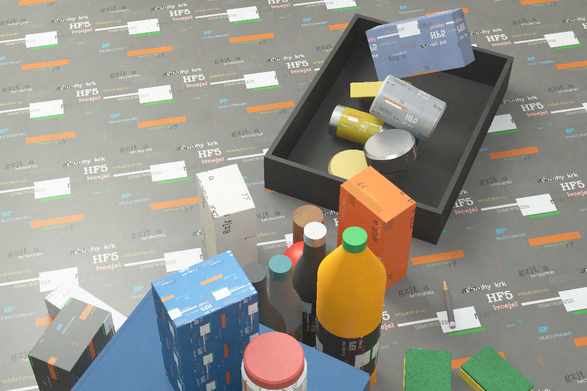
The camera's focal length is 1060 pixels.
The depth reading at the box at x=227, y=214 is 151.6 centimeters.
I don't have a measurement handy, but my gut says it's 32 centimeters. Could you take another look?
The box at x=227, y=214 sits 151.6 centimeters from the camera.
